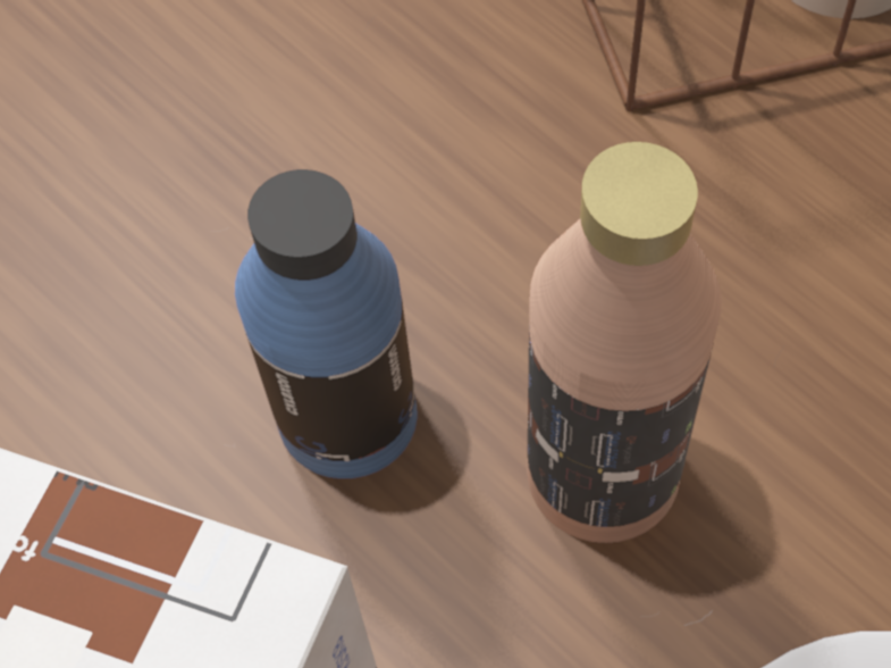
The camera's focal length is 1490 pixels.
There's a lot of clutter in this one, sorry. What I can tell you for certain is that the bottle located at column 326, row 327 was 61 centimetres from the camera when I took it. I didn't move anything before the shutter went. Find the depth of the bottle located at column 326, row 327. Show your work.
Distance = 61.0 cm (as stated)
Answer: 61.0 cm
